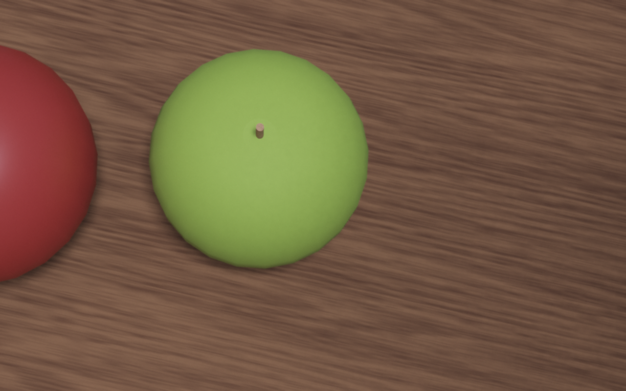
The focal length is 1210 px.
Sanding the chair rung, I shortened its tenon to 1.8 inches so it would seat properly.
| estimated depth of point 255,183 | 15 inches |
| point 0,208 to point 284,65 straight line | 4 inches |
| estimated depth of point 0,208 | 14.7 inches |
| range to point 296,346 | 17.2 inches |
